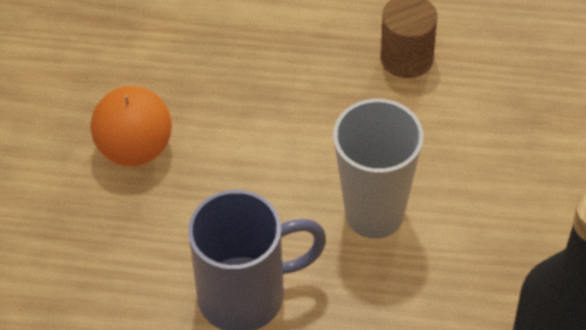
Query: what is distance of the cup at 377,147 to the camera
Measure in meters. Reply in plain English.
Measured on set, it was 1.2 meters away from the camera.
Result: The camera sees the cup at 377,147 at a depth of 1.2 meters.
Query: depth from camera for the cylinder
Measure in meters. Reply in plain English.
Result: The cylinder is at a depth of 1.27 meters.
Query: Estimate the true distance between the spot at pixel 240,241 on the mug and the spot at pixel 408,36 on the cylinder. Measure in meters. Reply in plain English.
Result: A straight line from the spot at pixel 240,241 on the mug to the spot at pixel 408,36 on the cylinder would be 0.23 meters long.
